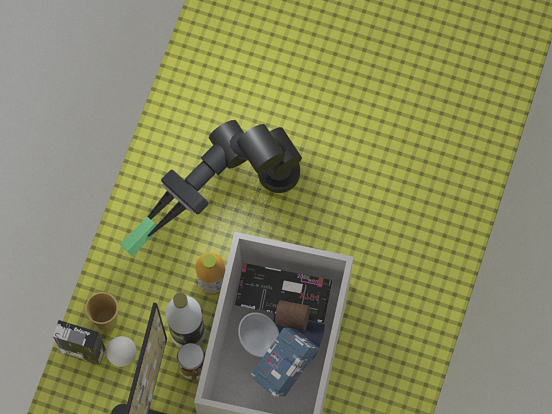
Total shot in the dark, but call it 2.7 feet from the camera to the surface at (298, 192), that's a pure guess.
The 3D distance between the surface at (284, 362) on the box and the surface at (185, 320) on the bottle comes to 0.7 feet.
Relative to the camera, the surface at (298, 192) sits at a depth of 13.7 feet.
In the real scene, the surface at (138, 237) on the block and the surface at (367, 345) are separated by 1.9 feet, point to point.
